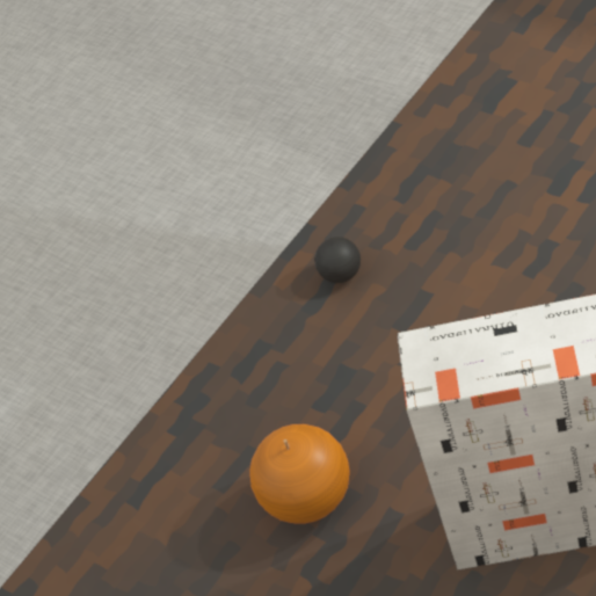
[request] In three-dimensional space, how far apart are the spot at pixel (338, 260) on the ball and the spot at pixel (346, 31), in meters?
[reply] I get 1.388 m.
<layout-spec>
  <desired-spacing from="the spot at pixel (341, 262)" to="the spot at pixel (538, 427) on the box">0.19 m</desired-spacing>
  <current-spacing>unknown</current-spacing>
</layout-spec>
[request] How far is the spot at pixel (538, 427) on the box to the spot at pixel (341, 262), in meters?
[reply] Estimated: 0.348 m.
